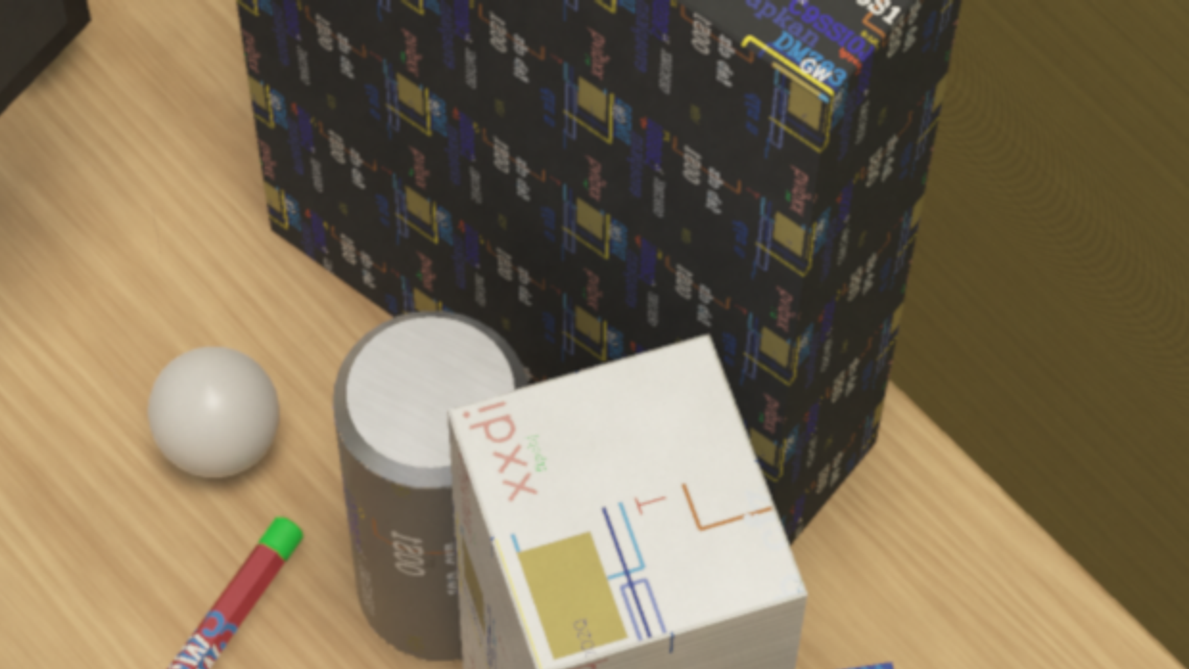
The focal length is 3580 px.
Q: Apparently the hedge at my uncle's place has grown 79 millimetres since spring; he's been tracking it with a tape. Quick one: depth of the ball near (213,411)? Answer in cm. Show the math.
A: Actual size ~ 3.9 cm
Opposite edges: (148, 412), (279, 412)
Size in pixels = 279 - 148 = 131 px
Distance = focal length * actual size / size in pixels = 3580 * 3.9 / 131 = 106.6 cm
